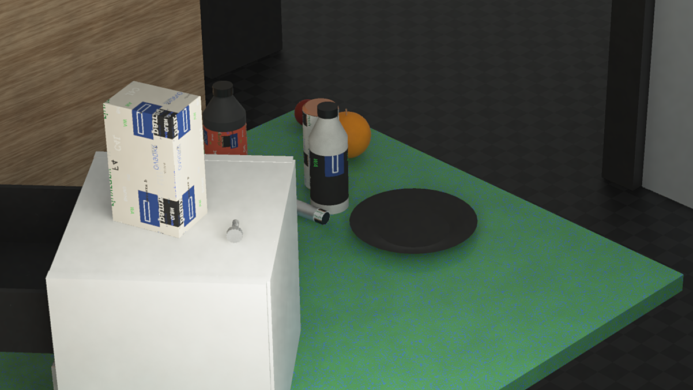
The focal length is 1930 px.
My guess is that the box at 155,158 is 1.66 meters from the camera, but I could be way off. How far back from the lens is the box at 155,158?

2.22 meters

